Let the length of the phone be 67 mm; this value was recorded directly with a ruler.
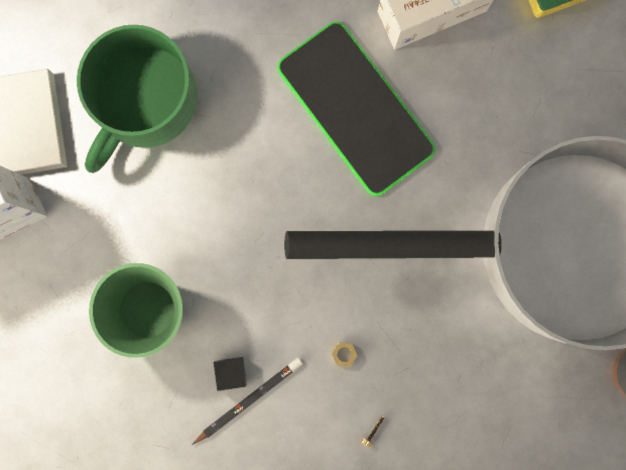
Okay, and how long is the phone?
67 mm end to end.
